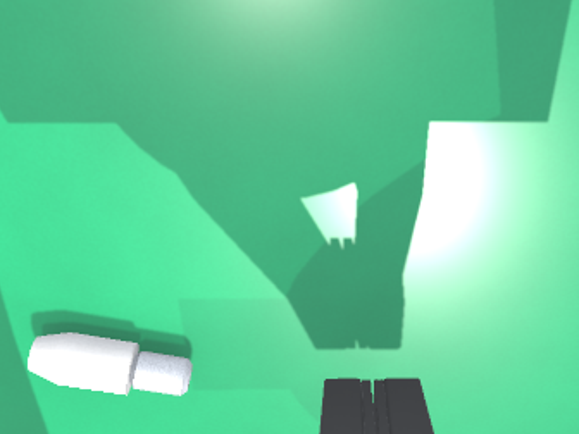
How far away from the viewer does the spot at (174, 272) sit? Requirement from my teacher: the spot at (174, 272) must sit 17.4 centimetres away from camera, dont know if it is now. Maybe 15.6 centimetres.
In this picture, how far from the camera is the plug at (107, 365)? Depth: 15.7 centimetres.
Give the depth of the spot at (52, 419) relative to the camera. Approximately 18.3 centimetres.
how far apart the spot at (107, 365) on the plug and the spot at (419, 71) It's about 9.7 centimetres.
